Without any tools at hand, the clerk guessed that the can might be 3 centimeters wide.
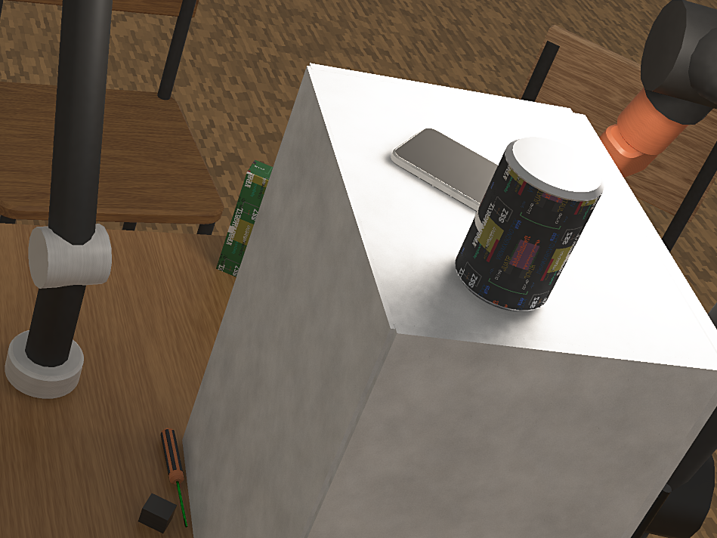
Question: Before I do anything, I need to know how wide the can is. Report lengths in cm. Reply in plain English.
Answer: Around 7.2 centimeters, I'd say.

